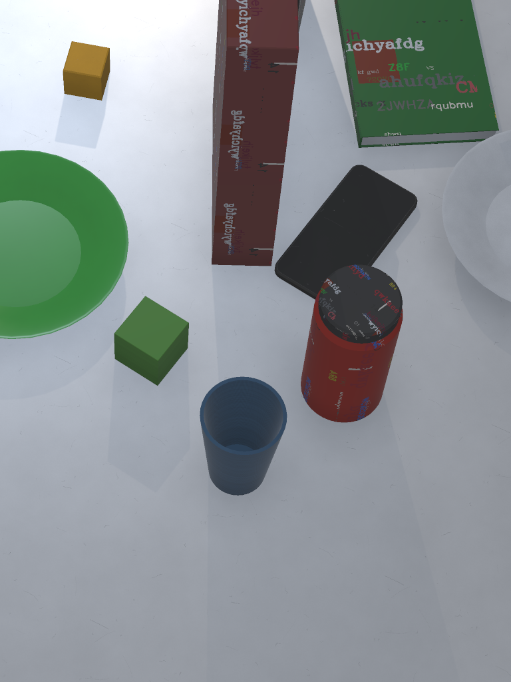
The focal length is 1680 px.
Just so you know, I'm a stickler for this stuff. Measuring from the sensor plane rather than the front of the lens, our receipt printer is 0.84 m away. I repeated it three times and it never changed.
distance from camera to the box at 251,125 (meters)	1.31
